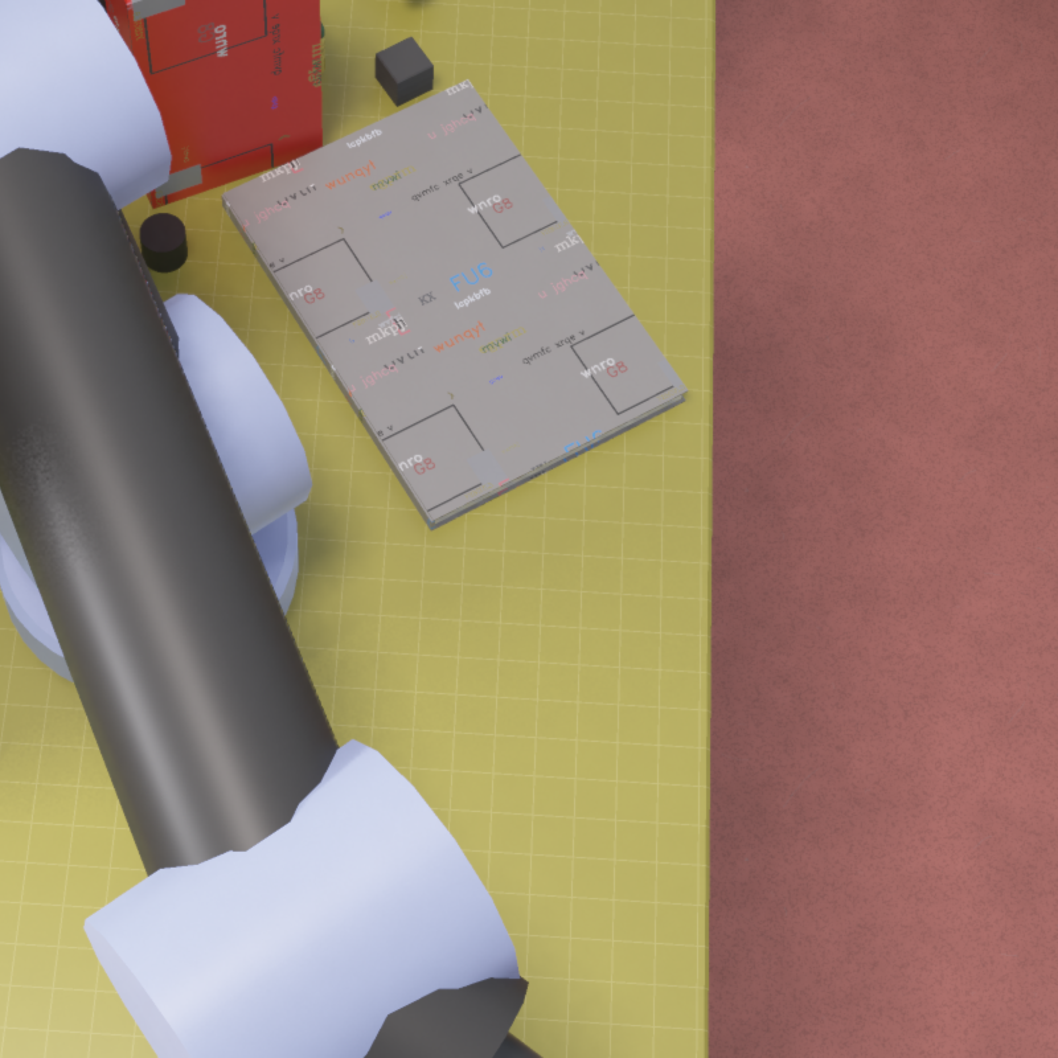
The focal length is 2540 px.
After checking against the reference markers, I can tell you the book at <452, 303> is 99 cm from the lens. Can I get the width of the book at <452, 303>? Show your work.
Distance = 99.0 cm, as given
Edge pixels: (332, 375), (569, 223)
Size in pixels = sqrt((569 - 332)^2 + (375 - 223)^2) = 282 px
Physical size = distance * size in pixels / focal length = 99.0 * 282 / 2540 = 11.0 cm
